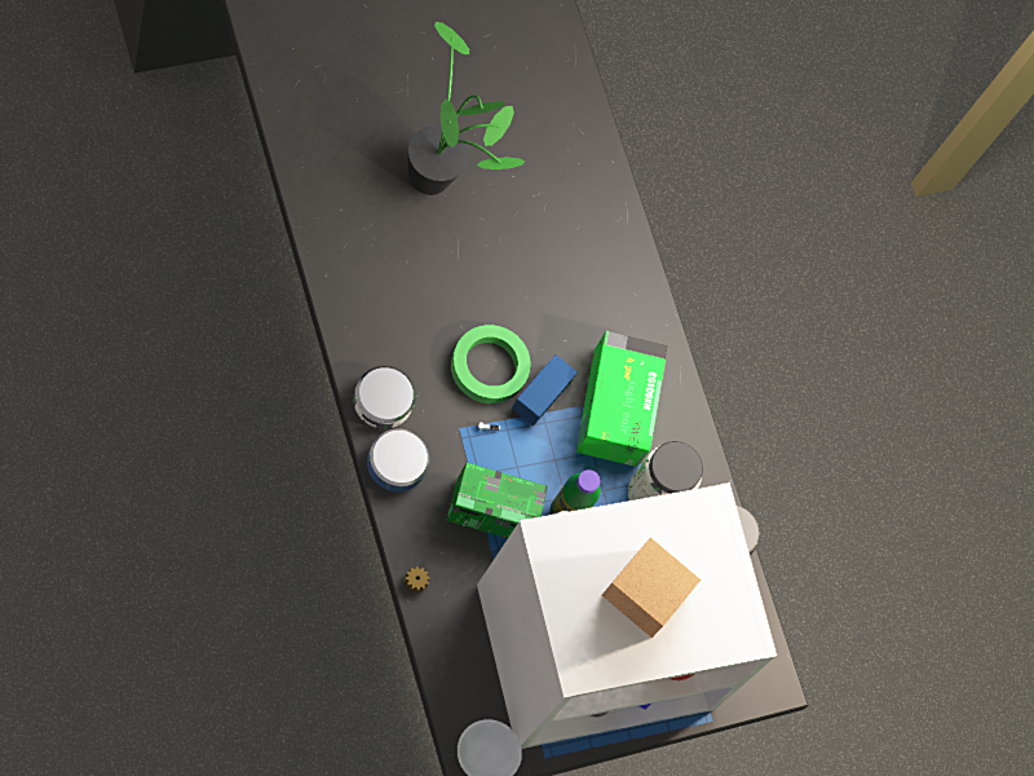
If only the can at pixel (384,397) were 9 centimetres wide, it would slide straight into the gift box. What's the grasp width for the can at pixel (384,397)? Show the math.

Depth: about 381.3 cm
Opposite edges: (358, 384), (410, 410)
Size in the image = sqrt((410 - 358)^2 + (410 - 384)^2) = 58 px
Focal length: about 2700 px
True size = depth * size in the image / focal length = 381.3 * 58 / 2700 = 8.2 cm
